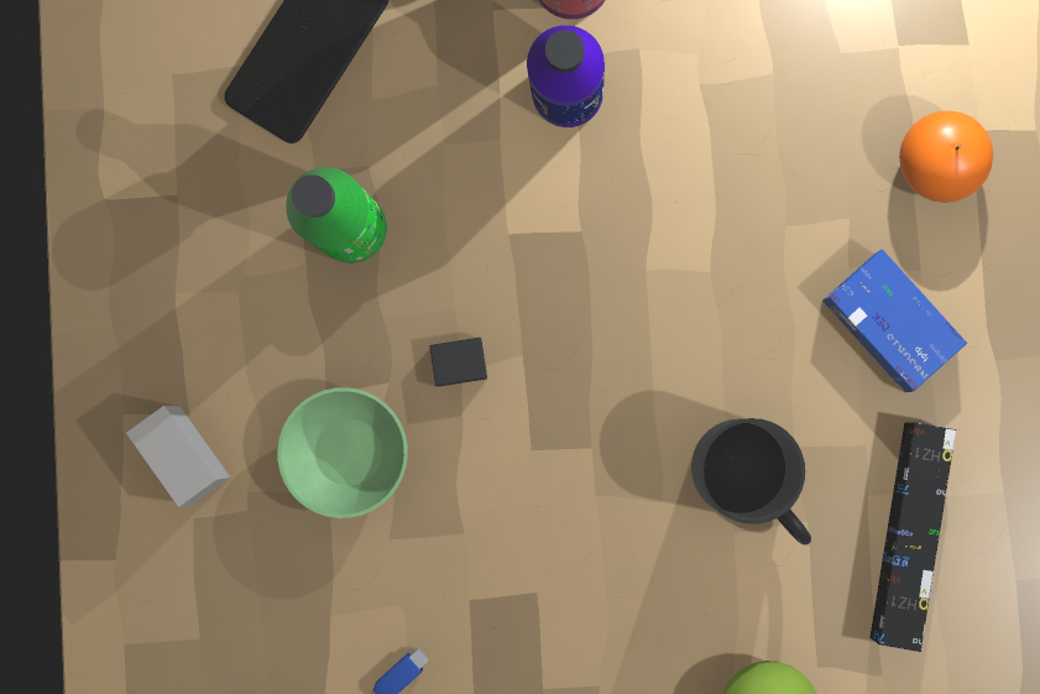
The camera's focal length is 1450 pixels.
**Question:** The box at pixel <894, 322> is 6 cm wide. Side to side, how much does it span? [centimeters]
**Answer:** 6 cm

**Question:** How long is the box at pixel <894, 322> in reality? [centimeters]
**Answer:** About 10 cm

